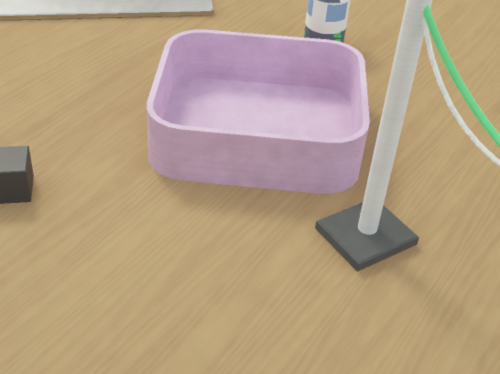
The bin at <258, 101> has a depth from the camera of 101.2 cm.
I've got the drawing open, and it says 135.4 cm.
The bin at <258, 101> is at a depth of 135.4 cm.
